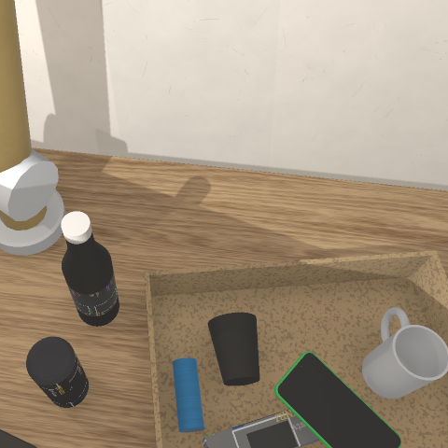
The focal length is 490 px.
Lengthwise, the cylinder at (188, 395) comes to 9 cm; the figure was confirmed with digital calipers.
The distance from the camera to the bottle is 58 cm.
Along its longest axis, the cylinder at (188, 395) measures 9 cm.
